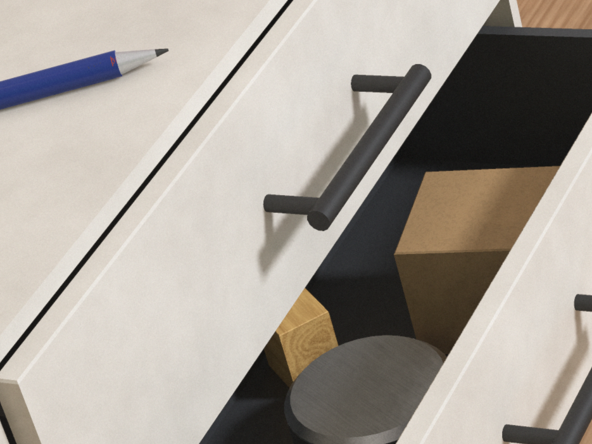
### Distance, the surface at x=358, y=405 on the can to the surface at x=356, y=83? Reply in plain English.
roughly 15.6 centimeters

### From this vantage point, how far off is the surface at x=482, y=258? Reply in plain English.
Close to 119.6 centimeters.

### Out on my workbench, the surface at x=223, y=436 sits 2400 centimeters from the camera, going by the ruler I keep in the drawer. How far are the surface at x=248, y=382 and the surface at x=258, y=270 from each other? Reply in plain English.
Around 20.3 centimeters, point to point.

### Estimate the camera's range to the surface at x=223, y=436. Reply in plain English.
It looks closer to 123 centimeters, so I'd double-check that 2400 centimeters.

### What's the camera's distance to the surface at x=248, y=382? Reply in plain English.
It's 126.2 centimeters away.

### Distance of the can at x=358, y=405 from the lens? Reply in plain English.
The camera is 116.7 centimeters from the can at x=358, y=405.

